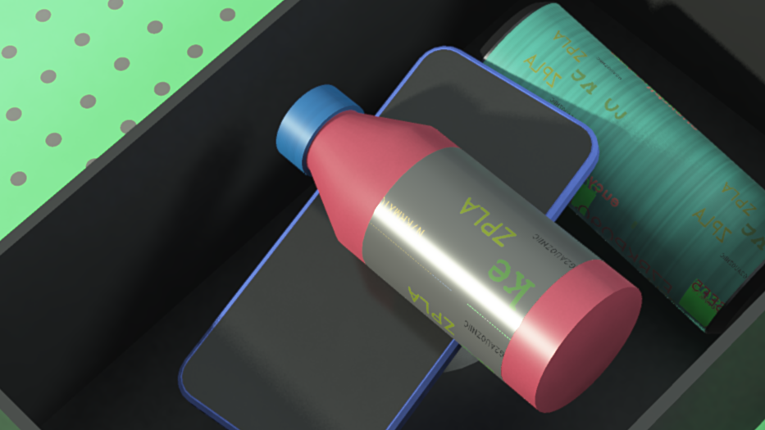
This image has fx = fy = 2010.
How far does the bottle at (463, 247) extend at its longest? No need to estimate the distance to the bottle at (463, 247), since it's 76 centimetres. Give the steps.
Distance = 76.0 cm (as stated)
Edge pixels: (294, 105), (607, 365)
Apparent size = sqrt((607 - 294)^2 + (365 - 105)^2) = 407 px
Actual size = distance * apparent size / focal length = 76.0 * 407 / 2010 = 15.4 cm
